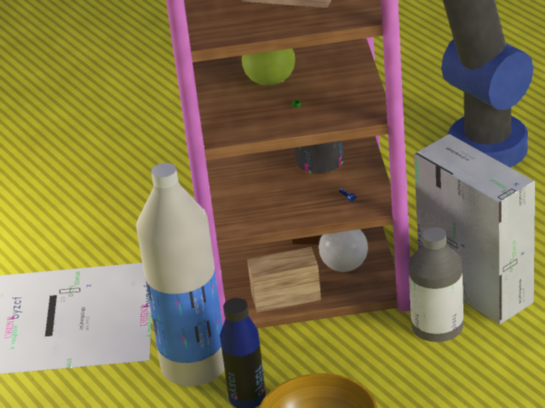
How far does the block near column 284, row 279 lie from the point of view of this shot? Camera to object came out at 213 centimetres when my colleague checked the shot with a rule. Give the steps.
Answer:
Distance ≈ 213.0 cm, as given
No estimate is needed, so the answer is 213.0 cm.
